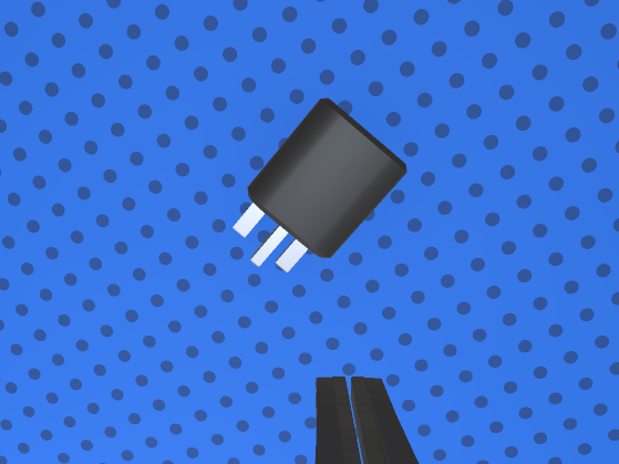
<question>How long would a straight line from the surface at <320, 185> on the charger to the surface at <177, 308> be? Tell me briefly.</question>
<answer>The distance is about 93 mm.</answer>
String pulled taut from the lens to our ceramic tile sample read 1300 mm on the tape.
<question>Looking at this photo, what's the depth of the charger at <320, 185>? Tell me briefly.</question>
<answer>184 mm or so.</answer>
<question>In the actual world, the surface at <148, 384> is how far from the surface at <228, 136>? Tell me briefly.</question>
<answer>That's roughly 117 mm.</answer>
